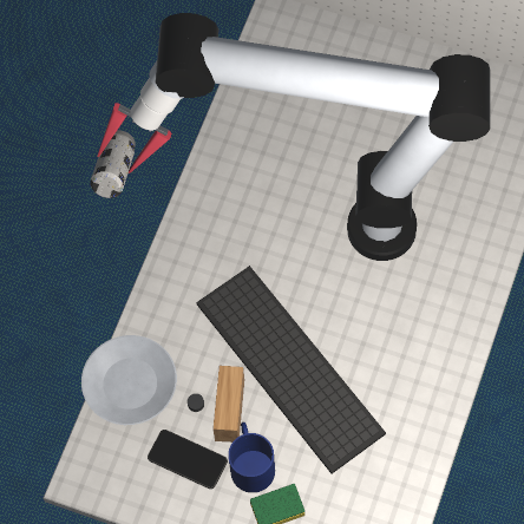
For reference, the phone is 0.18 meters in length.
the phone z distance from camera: 4.58 meters
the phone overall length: 0.18 meters
